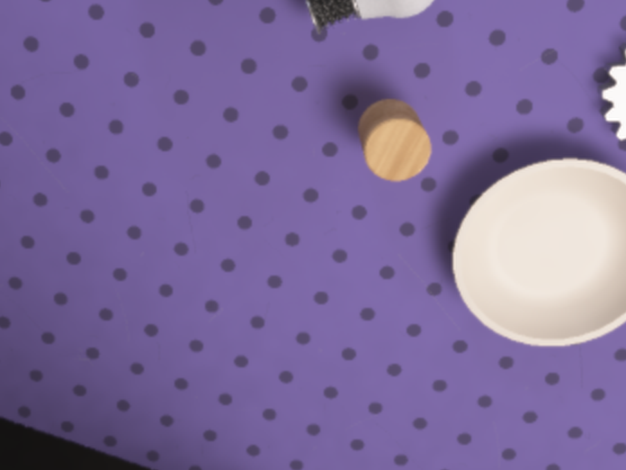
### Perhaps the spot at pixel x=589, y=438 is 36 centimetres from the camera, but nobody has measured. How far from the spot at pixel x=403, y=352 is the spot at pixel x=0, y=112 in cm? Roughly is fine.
Around 20 centimetres, point to point.

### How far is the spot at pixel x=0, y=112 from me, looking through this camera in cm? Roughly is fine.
That's 36 centimetres.

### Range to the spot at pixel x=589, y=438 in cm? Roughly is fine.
Around 43 centimetres.

